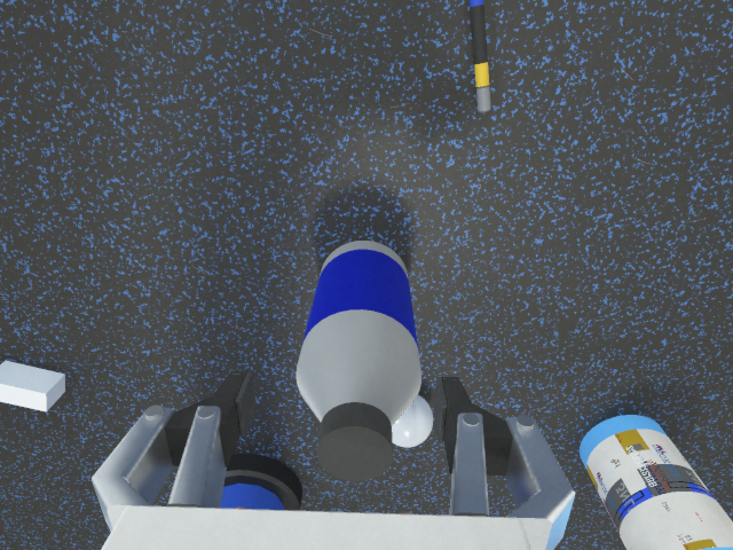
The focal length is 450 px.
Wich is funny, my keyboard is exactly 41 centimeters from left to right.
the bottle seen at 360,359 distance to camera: 19 centimeters
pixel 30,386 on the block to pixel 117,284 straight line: 11 centimeters
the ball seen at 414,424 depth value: 32 centimeters
